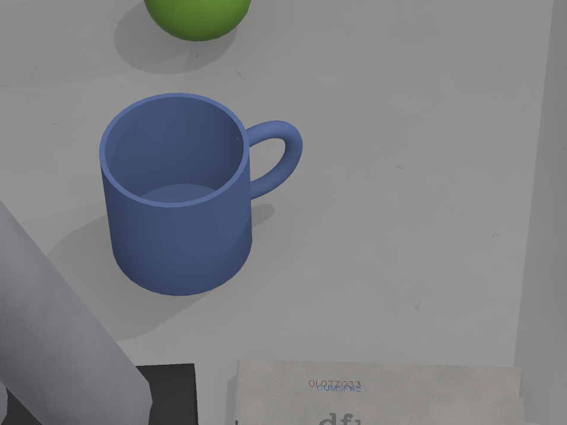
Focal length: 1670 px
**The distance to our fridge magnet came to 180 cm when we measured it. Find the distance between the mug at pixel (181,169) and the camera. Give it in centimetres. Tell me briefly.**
Estimated at 97.4 cm.

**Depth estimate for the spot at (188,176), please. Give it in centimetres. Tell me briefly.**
It's roughly 97.9 cm from the lens.

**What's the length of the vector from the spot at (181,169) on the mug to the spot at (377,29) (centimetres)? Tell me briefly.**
Around 17.7 cm, point to point.

